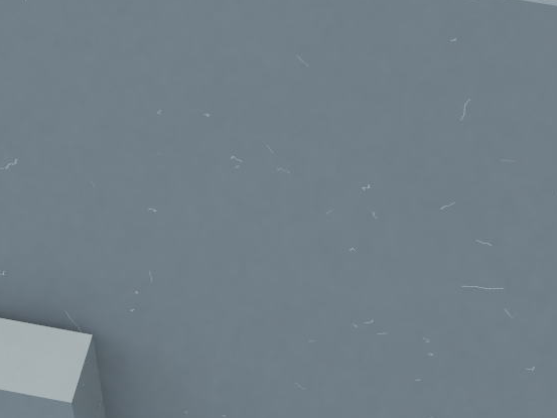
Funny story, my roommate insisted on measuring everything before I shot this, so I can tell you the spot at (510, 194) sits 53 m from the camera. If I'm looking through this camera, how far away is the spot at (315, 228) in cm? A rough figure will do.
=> approx. 56 cm
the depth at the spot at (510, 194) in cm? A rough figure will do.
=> About 53 cm, going by the photo. Is 53 m a typo?
